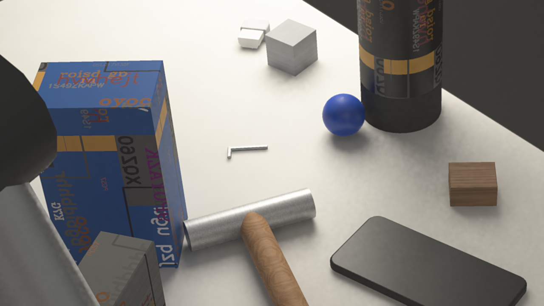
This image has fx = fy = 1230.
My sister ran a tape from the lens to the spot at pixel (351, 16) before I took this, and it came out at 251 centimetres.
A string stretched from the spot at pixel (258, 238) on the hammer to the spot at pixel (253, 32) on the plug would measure 32.3 centimetres.
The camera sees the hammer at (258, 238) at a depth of 100.1 centimetres.
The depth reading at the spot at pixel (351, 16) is 251 centimetres.
